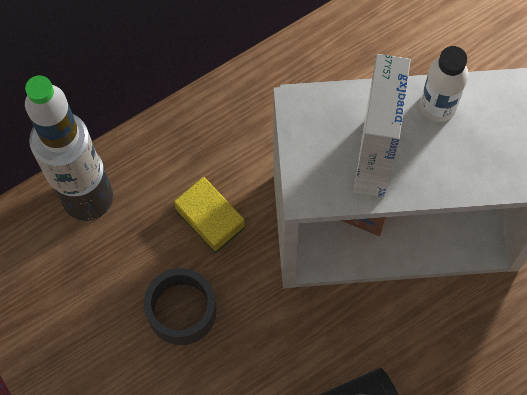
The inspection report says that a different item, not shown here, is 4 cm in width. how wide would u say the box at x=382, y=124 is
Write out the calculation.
Distance from the camera ≈ 117.0 cm
Opposite edges: (364, 123), (400, 128)
Apparent span = sqrt((400 - 364)^2 + (128 - 123)^2) = 36 px
Focal length ≈ 1150 px
Actual span = distance from the camera * apparent span / focal length = 117.0 * 36 / 1150 = 3.7 cm
